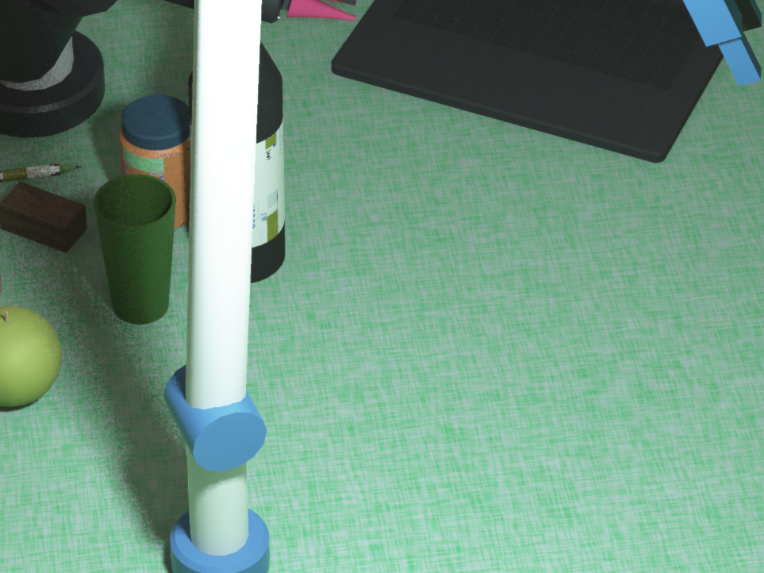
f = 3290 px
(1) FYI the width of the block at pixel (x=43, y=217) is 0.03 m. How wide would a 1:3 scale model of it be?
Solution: 0.01 m
